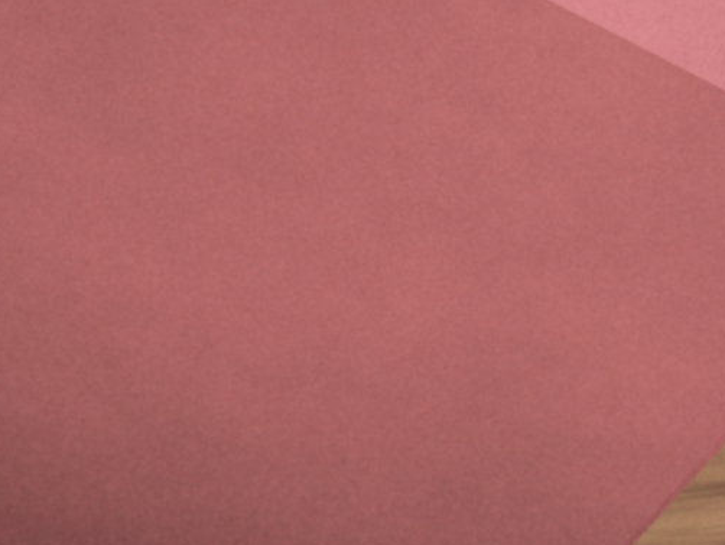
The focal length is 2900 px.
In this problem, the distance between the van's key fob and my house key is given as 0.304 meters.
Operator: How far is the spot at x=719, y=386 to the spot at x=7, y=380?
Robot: roughly 0.13 meters
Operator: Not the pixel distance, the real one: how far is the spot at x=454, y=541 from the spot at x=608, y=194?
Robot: roughly 0.101 meters
